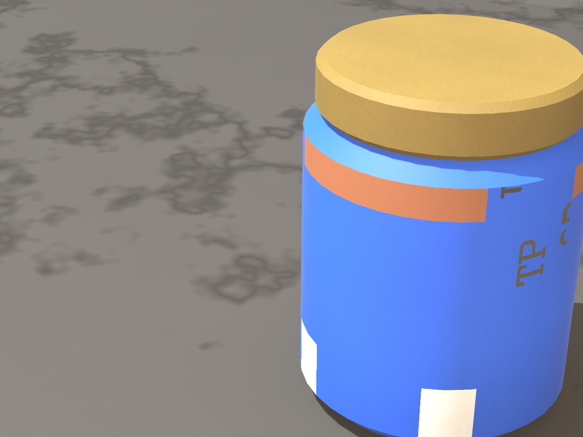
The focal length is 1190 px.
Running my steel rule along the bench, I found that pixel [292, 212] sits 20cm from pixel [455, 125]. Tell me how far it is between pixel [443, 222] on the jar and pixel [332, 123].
4.3cm
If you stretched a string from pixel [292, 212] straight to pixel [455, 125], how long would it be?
20cm
